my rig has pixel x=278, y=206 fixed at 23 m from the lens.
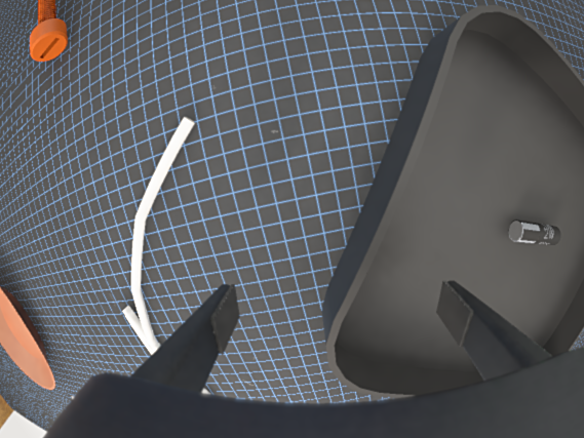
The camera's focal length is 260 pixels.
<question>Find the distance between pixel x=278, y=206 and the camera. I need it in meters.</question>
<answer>Roughly 0.14 m. The 23 m figure must have the wrong number or unit.</answer>
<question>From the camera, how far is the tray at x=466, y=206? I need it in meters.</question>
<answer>0.13 m</answer>
